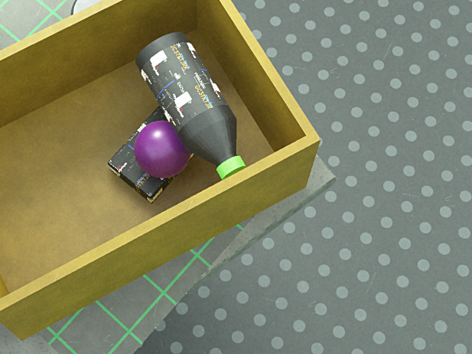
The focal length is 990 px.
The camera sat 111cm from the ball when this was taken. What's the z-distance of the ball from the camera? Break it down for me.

Distance ≈ 111.0 cm (as stated)
No estimate is needed, so the answer is 111.0 cm.
